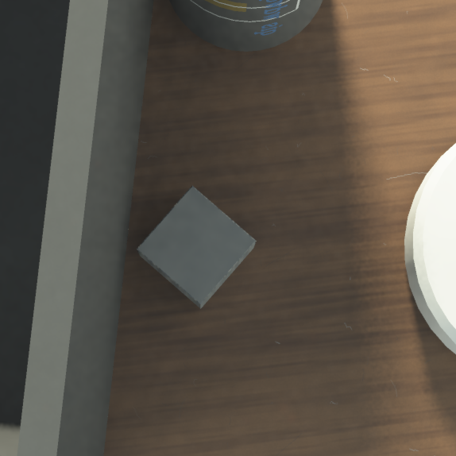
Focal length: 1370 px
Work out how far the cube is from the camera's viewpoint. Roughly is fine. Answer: Around 62 centimetres
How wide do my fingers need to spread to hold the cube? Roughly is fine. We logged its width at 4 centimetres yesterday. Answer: 4 centimetres
